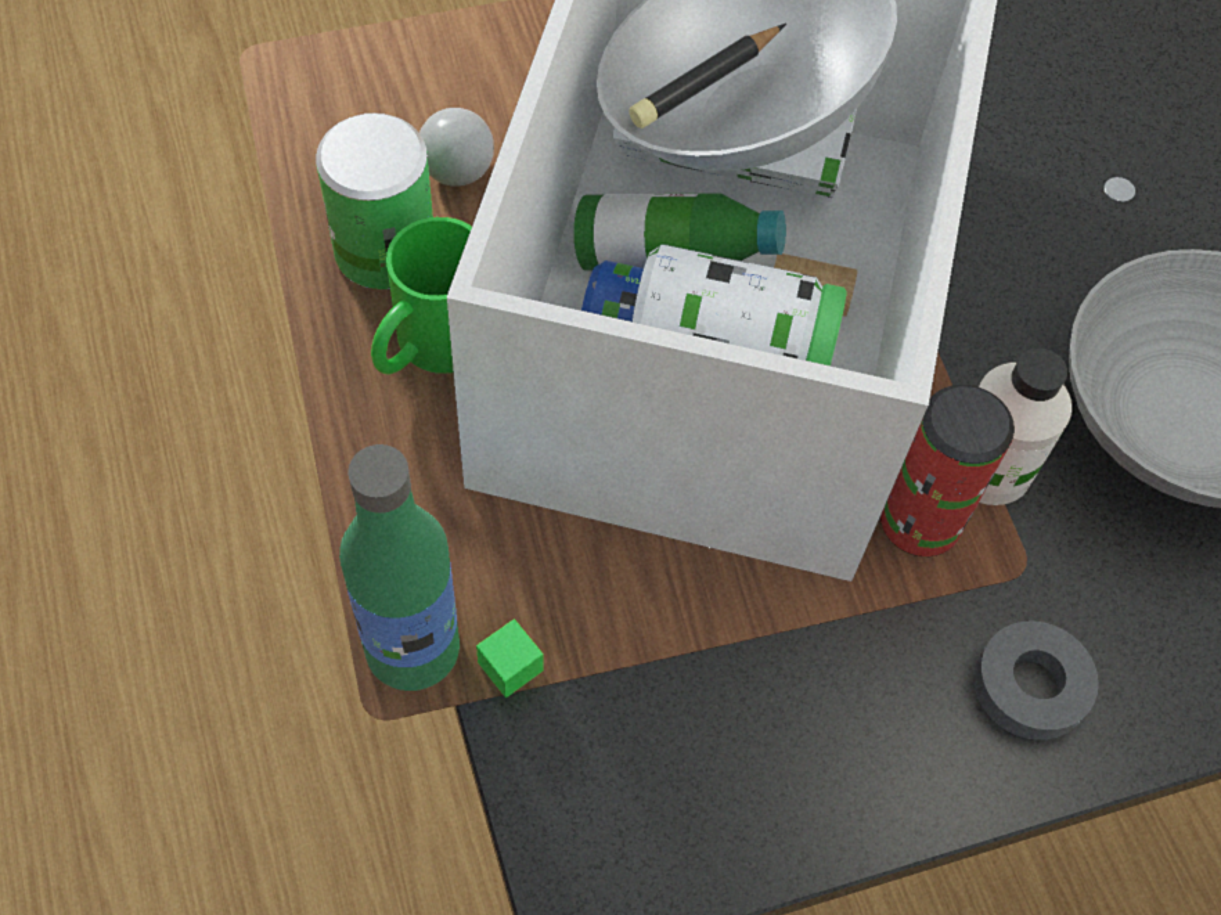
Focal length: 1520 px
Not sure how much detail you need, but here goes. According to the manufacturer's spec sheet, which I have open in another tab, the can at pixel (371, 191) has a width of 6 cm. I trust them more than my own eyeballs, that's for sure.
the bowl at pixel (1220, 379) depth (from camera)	89 cm.
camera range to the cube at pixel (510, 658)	79 cm.
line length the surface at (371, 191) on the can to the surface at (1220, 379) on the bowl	51 cm.
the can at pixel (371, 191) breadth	6 cm.
